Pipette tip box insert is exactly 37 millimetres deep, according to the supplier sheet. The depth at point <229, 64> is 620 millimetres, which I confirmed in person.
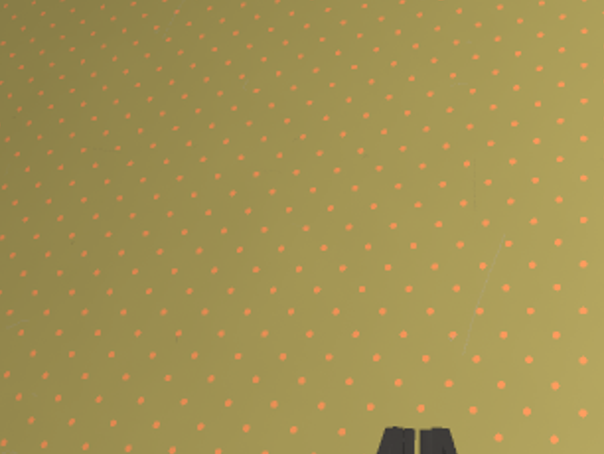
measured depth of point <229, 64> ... 620 millimetres.
